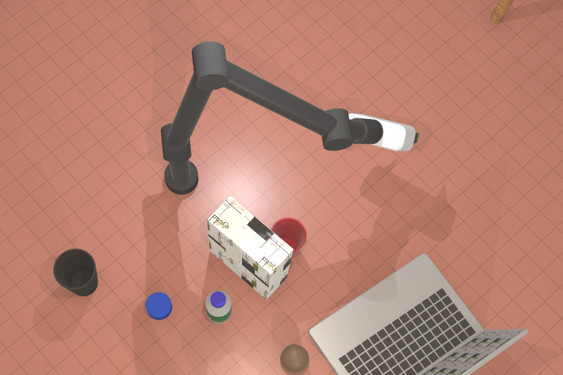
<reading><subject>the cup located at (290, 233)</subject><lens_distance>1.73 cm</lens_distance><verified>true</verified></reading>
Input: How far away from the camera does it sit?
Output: About 1.73 meters, going by the photo. Is 1.73 cm a typo?
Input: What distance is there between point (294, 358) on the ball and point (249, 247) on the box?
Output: approximately 0.25 meters
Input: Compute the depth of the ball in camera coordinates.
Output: approximately 1.62 meters
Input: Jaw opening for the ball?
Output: approximately 0.05 meters
